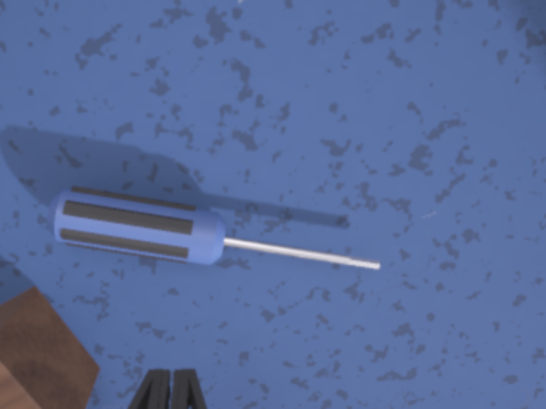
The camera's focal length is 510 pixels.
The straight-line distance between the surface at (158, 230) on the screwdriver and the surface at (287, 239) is 44 mm.
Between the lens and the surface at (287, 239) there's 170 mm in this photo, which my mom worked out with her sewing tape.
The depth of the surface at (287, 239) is 170 mm.
